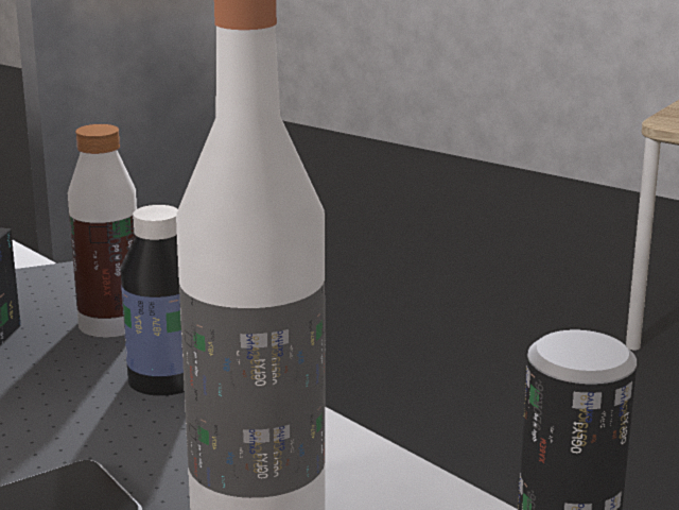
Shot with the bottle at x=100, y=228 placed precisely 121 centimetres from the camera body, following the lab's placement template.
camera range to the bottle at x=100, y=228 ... 121 centimetres
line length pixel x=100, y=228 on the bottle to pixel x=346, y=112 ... 395 centimetres
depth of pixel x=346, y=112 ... 511 centimetres
